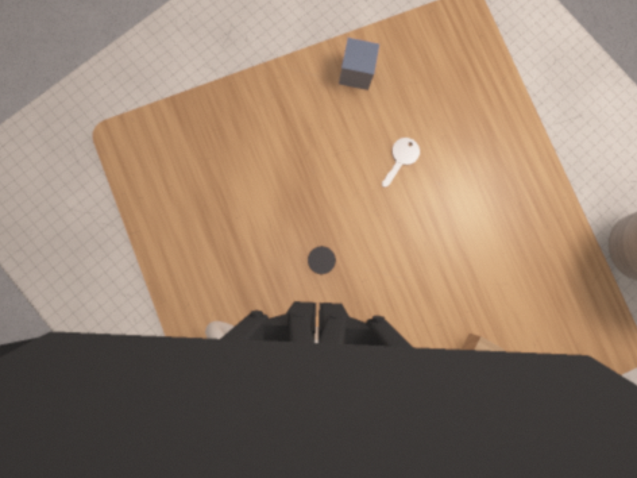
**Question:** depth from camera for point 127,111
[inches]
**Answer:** It's roughly 13 inches from the lens.

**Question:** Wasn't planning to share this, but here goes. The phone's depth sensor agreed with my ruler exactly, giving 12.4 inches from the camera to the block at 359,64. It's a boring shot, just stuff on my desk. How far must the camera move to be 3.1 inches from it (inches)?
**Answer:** That would be 9.3 inches.

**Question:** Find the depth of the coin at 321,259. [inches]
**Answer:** The camera is 12.6 inches from the coin at 321,259.

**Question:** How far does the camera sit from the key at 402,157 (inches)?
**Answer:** Depth: 13.1 inches.

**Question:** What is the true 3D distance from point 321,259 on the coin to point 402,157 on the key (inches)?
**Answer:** I get 4.3 inches.

